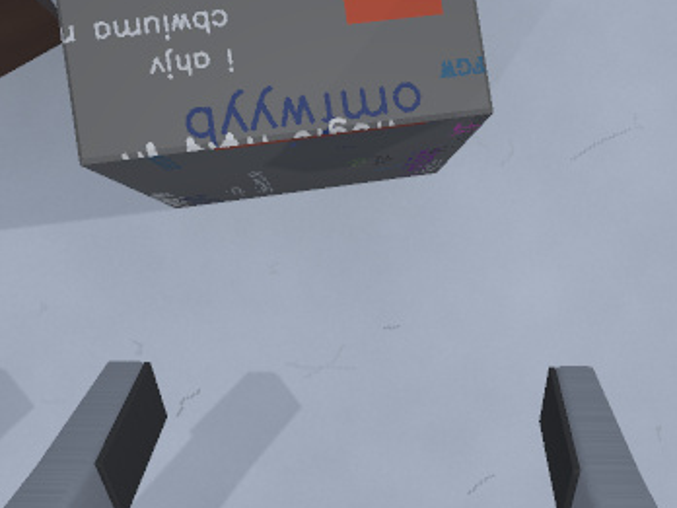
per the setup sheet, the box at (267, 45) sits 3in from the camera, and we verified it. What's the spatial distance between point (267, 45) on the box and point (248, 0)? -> 0.2in
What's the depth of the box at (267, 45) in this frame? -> 3in
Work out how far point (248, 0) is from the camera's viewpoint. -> 3in
